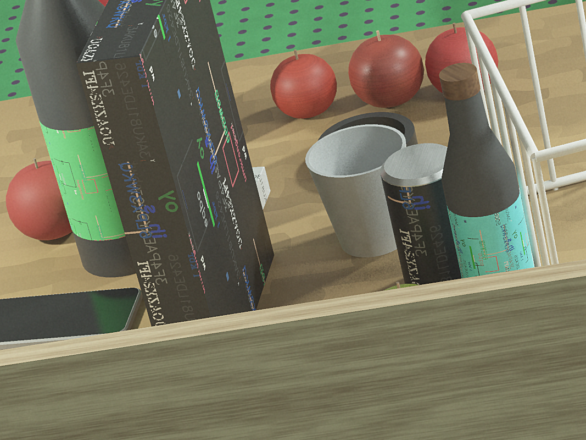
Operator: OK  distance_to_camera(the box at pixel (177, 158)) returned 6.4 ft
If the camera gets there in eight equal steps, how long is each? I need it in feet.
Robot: 0.8 ft.
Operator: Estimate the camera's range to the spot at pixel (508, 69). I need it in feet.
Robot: 7.9 ft.
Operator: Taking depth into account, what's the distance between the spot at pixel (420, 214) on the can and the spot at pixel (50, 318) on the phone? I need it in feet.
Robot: 1.2 ft.
